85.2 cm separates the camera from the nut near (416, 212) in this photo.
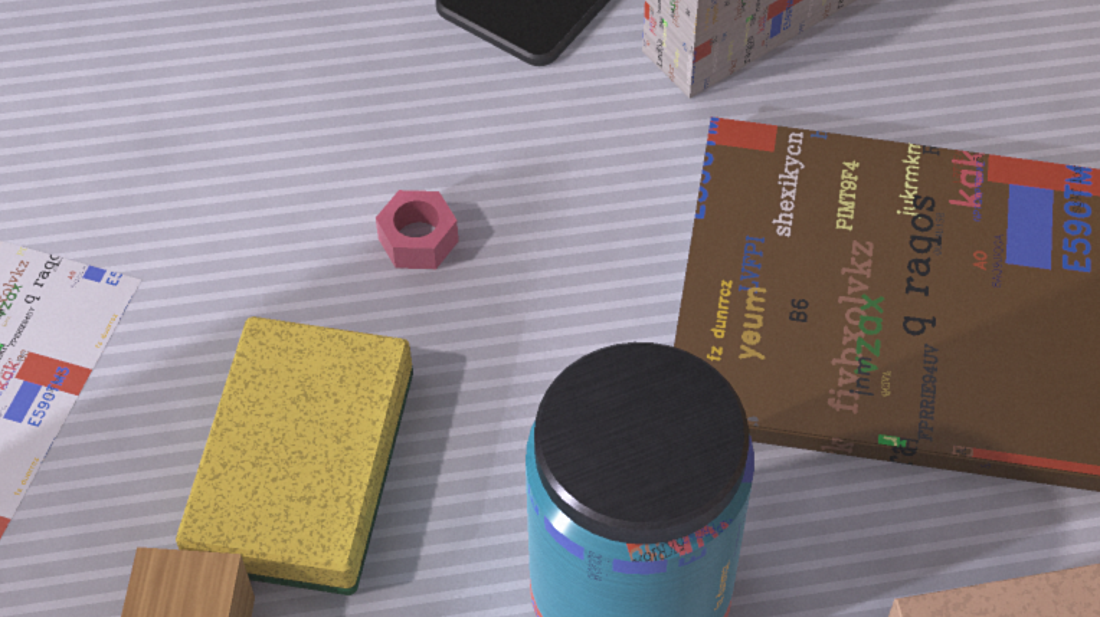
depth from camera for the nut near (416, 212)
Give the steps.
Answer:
Depth ≈ 85.2 cm (your figure)
So the depth is 85.2 cm.
